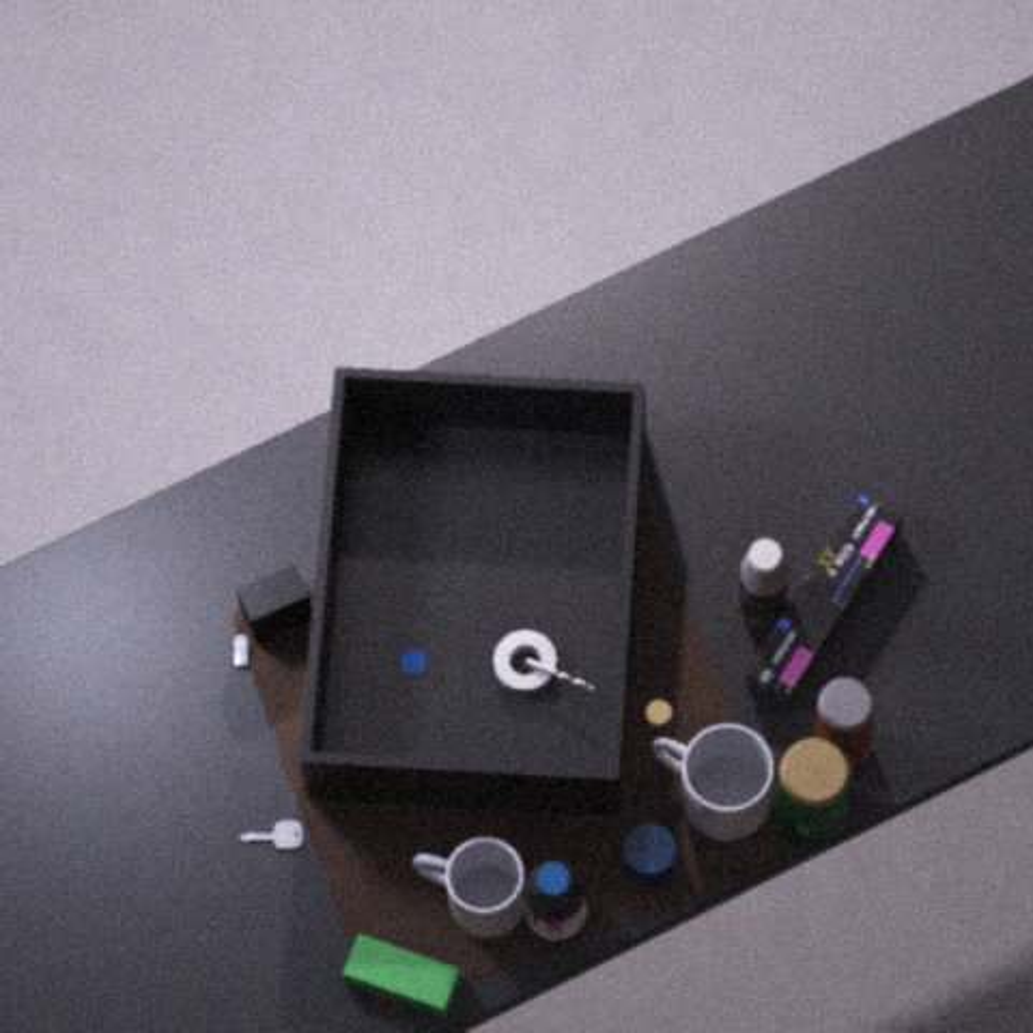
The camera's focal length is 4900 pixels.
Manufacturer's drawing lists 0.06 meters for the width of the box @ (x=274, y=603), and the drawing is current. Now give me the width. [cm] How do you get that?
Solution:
Actual size = 6.0 cm (given)
Answer: 6.0 cm
